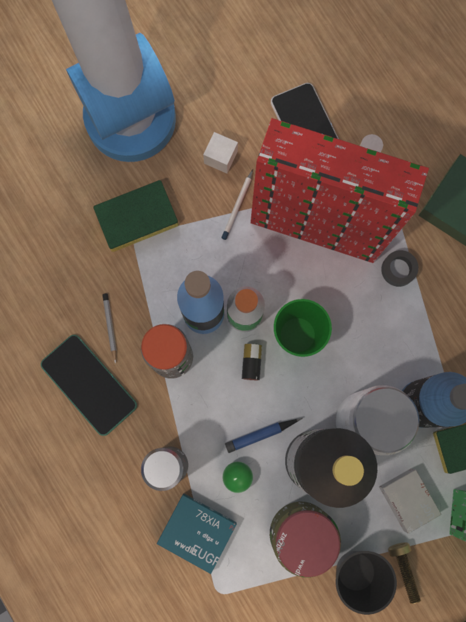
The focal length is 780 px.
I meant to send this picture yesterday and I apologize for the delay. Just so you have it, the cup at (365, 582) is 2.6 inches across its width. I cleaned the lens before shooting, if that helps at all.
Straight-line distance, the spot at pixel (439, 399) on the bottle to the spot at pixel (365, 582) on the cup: 9.7 inches.
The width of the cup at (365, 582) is 2.6 inches.
